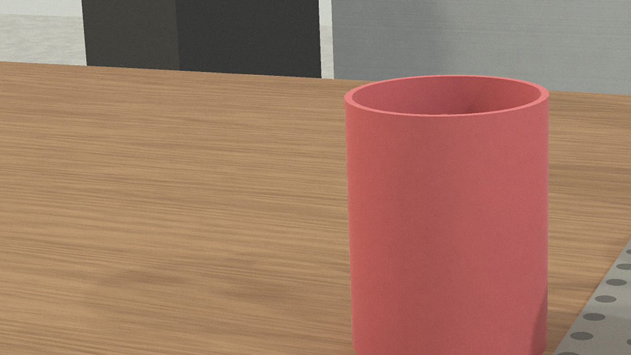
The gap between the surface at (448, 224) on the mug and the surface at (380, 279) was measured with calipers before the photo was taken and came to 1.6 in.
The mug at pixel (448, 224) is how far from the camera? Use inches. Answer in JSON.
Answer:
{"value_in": 22.2}
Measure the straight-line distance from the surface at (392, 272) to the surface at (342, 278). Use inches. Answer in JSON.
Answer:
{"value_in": 5.2}
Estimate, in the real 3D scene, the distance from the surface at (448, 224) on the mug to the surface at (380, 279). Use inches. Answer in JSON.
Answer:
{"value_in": 1.6}
